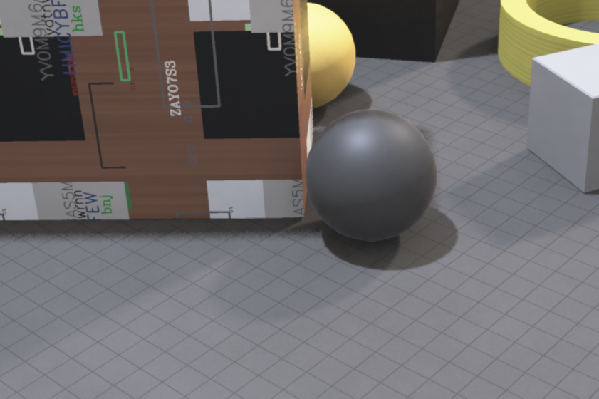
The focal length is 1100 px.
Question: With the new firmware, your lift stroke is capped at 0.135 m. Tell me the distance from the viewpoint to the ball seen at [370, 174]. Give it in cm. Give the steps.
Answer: True size ~ 3.8 cm
Opposite edges: (305, 174), (436, 174)
Size in pixels = 436 - 305 = 131 px
Depth = focal length * true size / size in pixels = 1100 * 3.8 / 131 = 31.9 cm
